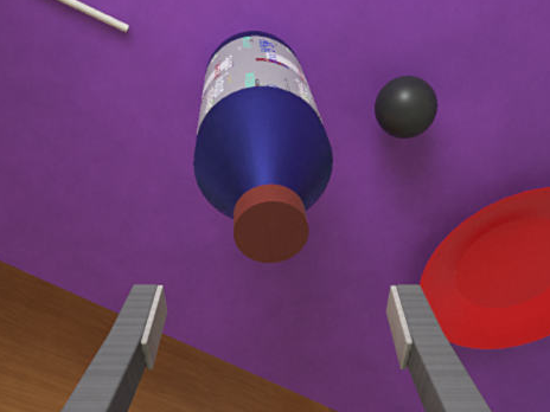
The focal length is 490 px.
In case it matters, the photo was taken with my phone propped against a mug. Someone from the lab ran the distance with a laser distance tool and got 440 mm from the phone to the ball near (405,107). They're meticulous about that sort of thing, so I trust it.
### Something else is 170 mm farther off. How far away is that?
Going by the figure you gave, it's 610 mm.

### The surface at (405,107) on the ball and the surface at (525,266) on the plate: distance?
Straight line: 316 mm.

